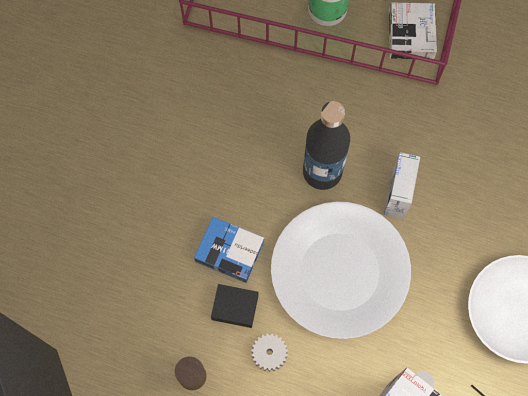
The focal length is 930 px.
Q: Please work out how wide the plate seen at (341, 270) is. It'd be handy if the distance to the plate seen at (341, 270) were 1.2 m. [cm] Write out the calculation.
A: Distance from the camera ≈ 133.9 cm
Endpoints: (271, 270), (410, 270)
Apparent span = 410 - 271 = 139 px
Physical span = distance from the camera × apparent span / focal length = 133.9 × 139 / 930 = 20.0 cm
